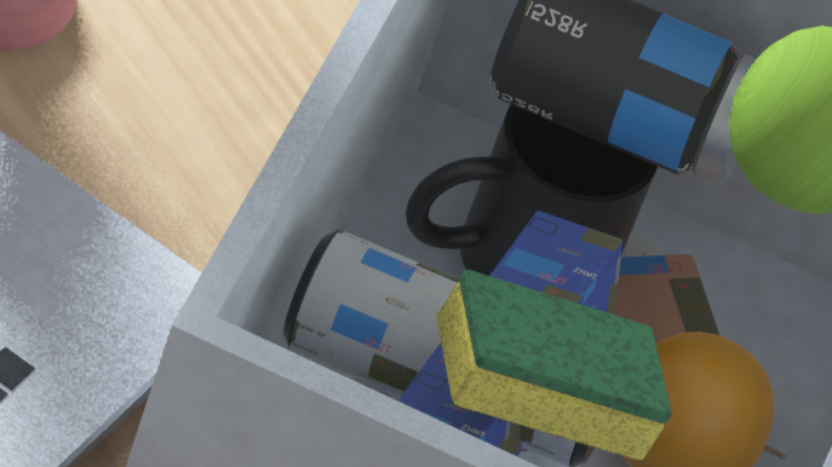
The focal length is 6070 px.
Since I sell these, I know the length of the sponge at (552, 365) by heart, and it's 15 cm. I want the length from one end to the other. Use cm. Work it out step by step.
Actual size: about 15.0 cm (as stated)
Answer: 15.0 cm
